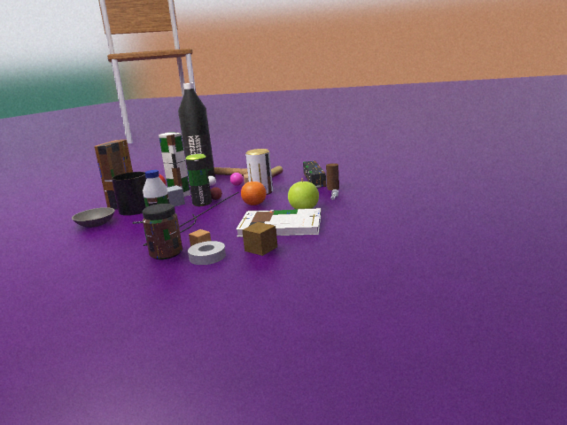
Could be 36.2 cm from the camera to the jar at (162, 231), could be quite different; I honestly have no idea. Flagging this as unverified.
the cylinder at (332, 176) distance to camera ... 123.5 cm
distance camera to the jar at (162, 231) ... 86 cm
